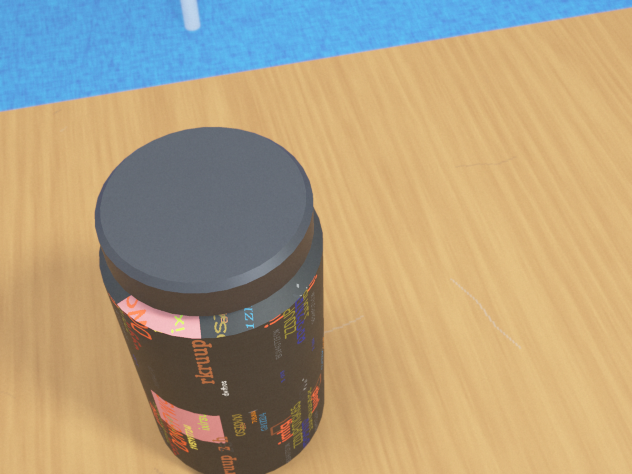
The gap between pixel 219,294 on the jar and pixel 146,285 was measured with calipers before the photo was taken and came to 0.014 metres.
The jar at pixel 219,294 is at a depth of 0.154 metres.
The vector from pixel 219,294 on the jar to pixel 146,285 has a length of 0.014 metres.
